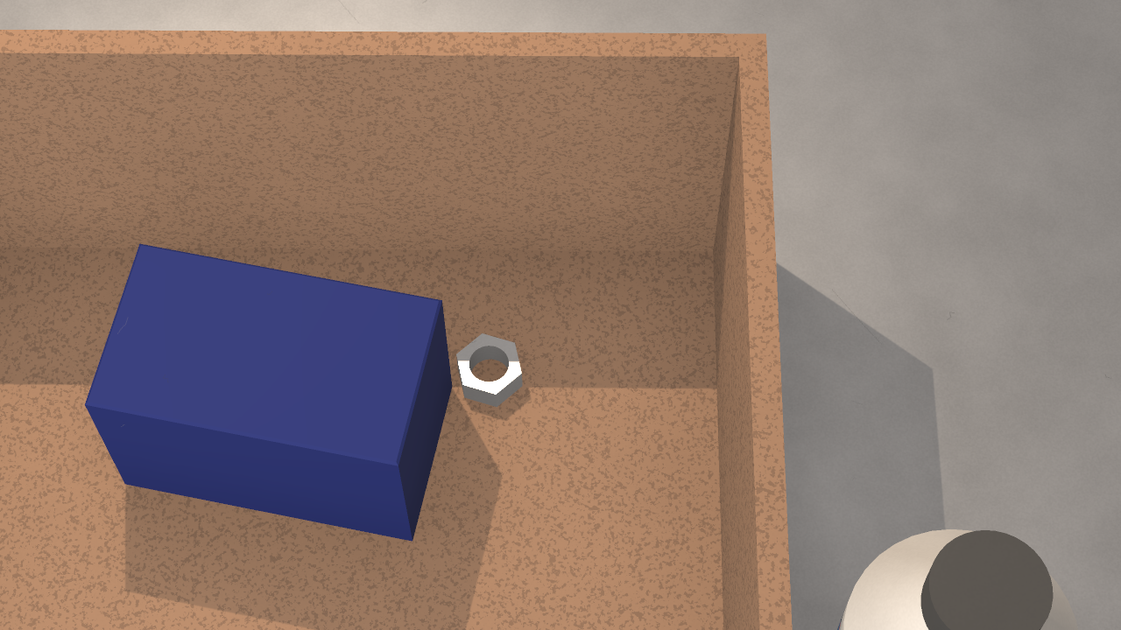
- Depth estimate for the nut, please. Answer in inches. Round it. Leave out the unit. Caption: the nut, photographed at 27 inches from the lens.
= 27
